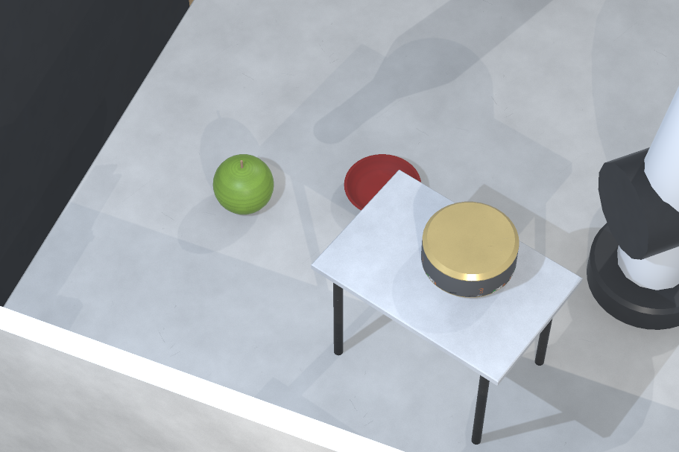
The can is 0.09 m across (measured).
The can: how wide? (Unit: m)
0.09 m
